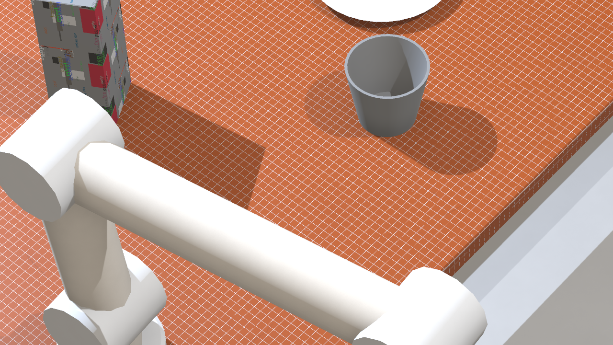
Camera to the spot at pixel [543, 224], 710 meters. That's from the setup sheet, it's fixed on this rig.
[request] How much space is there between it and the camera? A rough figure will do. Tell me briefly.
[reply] I think there's been a mix-up: it looks like 3.2 meters, not 710 meters.
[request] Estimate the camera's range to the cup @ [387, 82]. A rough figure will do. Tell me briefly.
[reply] The depth is 2.4 meters.
